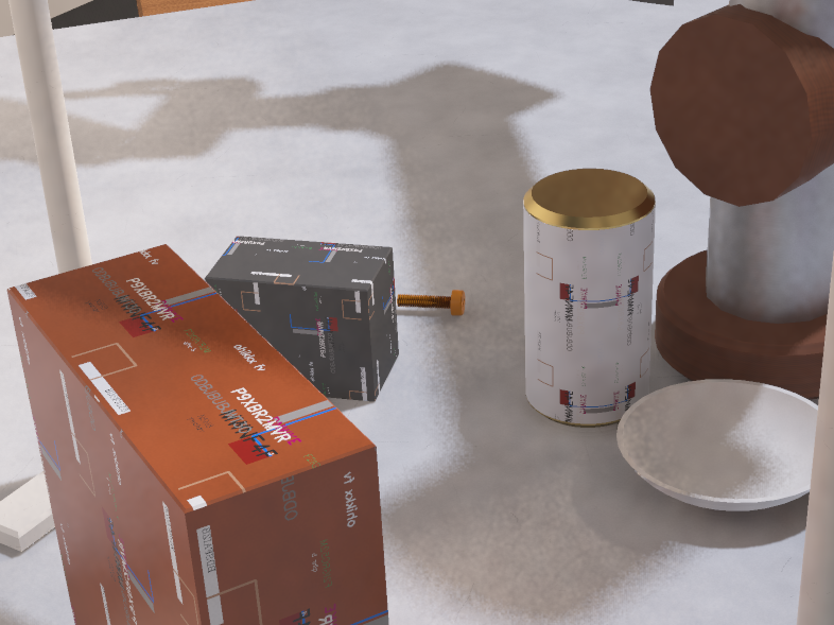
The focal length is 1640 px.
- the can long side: 133 mm.
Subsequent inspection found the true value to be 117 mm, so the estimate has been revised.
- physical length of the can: 117 mm.
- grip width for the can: 57 mm.
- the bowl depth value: 734 mm.
